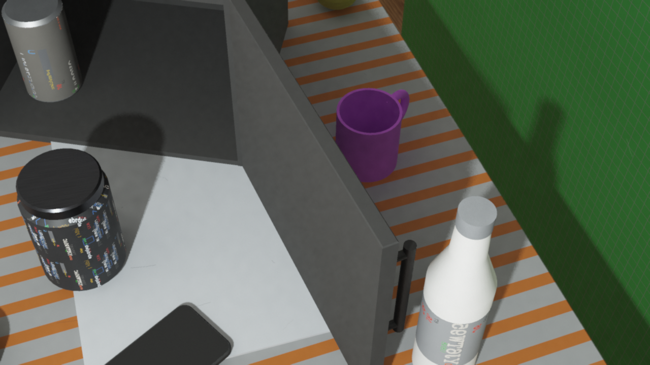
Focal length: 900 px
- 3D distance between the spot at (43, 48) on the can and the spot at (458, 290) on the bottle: 21.9 inches
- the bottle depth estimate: 28.8 inches
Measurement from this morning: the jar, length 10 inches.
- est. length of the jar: 10 inches
